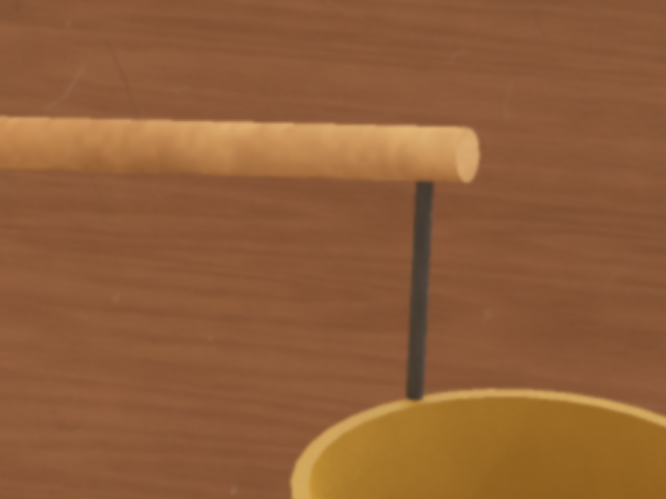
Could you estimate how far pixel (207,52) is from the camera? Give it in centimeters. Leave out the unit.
131.8

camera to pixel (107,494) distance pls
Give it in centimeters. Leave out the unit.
138

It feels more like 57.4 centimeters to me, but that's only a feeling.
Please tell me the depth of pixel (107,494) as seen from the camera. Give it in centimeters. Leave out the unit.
138

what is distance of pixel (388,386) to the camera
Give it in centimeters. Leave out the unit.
135.1

